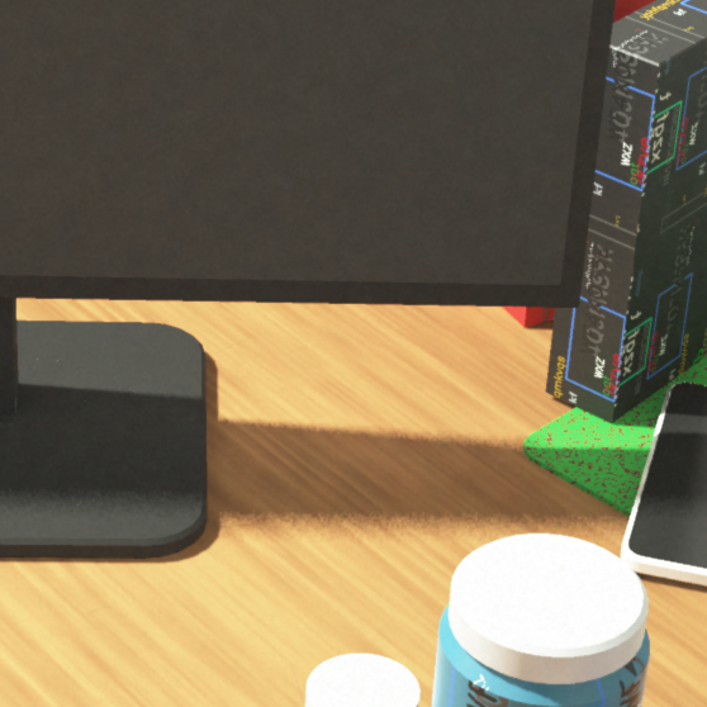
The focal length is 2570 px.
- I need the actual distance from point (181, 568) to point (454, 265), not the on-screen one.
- It's about 16.9 cm.
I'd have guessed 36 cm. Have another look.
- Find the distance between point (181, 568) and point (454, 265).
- I get 16.9 cm.
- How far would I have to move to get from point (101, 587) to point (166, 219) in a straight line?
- Looks like 15.2 cm.
